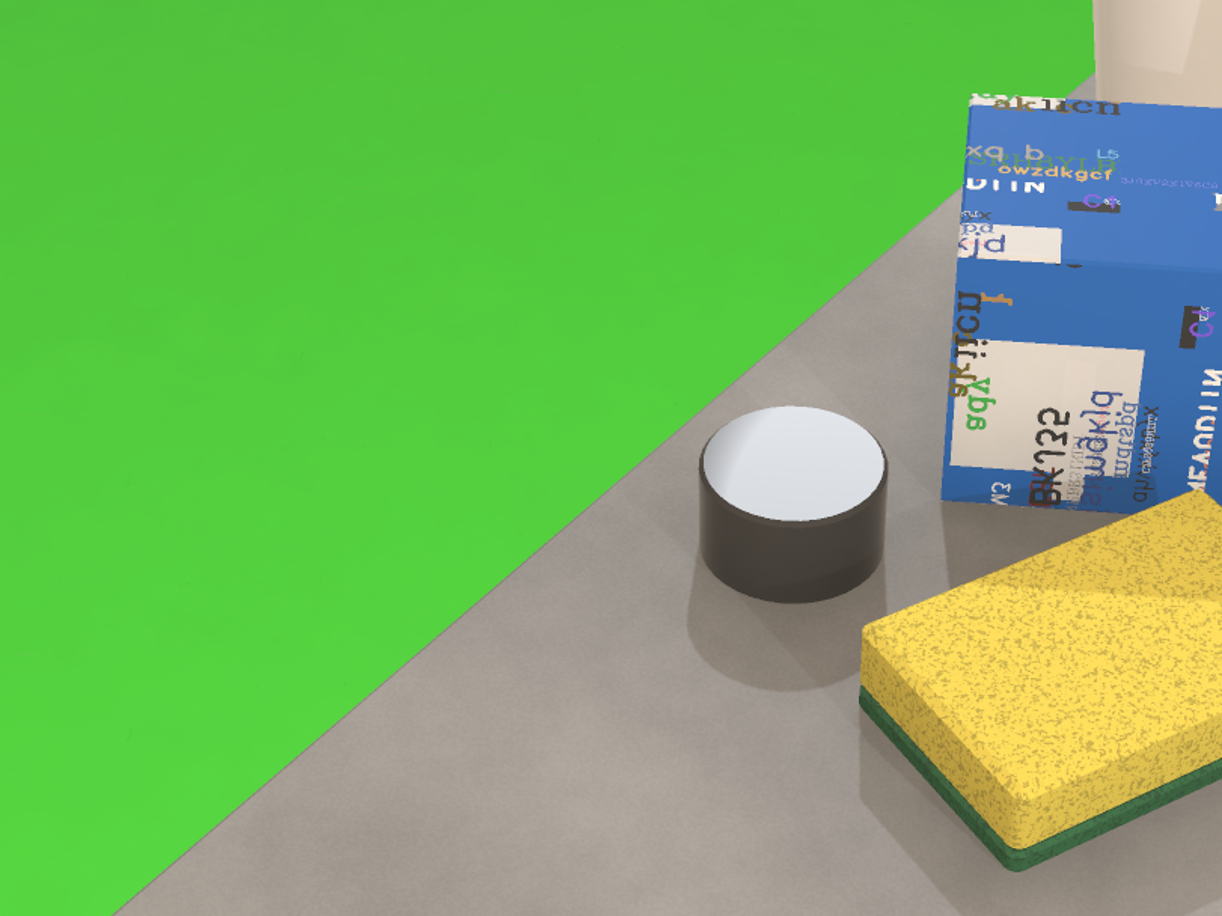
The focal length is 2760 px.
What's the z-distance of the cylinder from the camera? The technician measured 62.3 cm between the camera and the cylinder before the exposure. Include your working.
Distance ≈ 62.3 cm (your figure)
Answer: 62.3 cm
